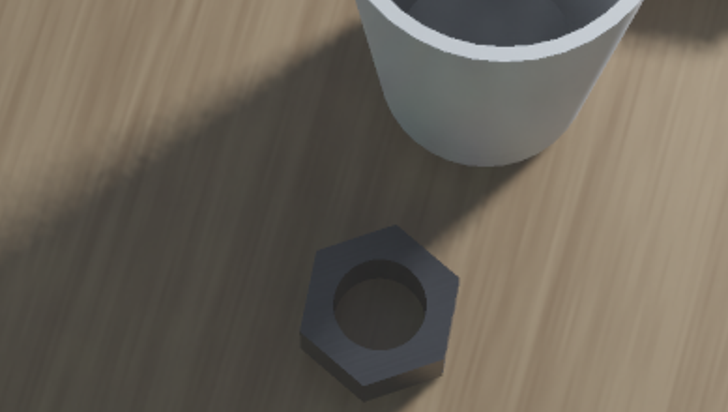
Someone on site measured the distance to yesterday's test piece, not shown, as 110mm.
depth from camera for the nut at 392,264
It's about 774mm away.

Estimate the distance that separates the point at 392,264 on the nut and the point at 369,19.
Around 81mm, point to point.

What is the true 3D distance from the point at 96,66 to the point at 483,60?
It comes to 142mm.

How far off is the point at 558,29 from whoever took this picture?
798mm or so.

